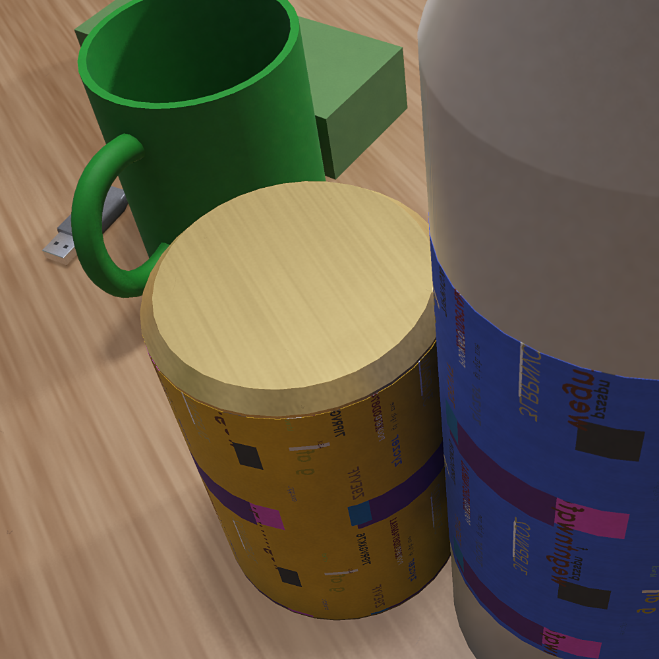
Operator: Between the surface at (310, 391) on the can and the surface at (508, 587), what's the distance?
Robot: roughly 65 mm
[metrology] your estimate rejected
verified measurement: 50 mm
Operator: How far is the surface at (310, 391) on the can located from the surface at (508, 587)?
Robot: 50 mm
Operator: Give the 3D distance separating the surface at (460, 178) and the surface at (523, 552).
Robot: roughly 72 mm
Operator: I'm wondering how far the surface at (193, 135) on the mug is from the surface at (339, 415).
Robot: roughly 111 mm
